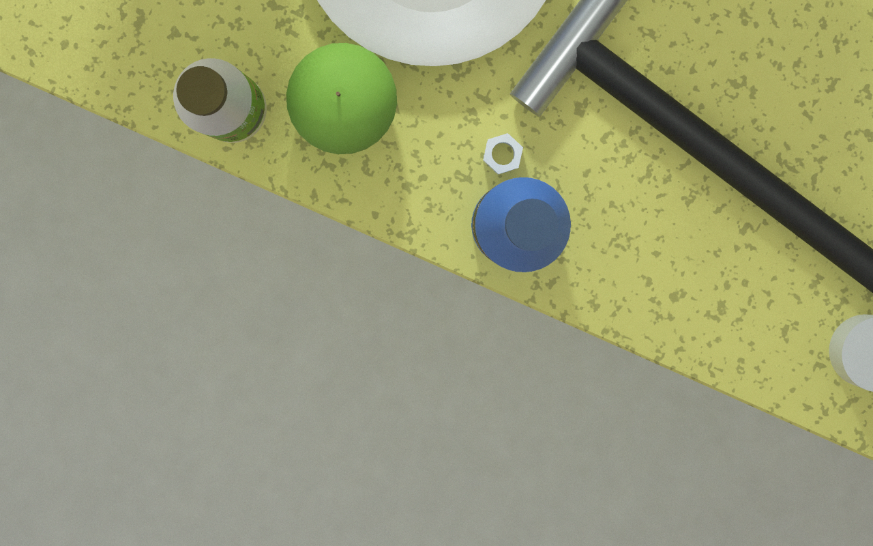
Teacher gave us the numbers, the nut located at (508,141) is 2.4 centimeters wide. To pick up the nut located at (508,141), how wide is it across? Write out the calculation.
Actual size ≈ 2.4 cm (given)
Answer: 2.4 cm
